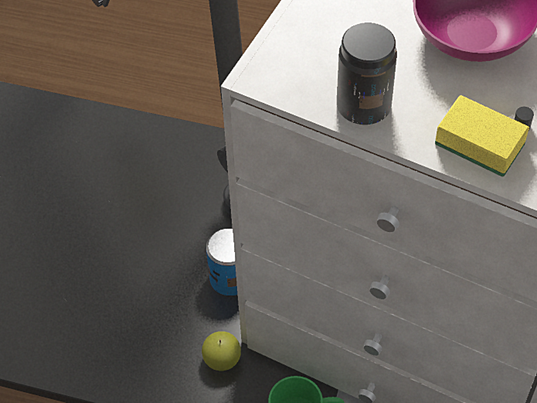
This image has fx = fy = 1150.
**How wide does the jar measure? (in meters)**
~0.07 meters

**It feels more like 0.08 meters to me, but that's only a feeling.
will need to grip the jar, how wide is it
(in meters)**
~0.07 meters

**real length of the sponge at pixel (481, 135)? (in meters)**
~0.09 meters

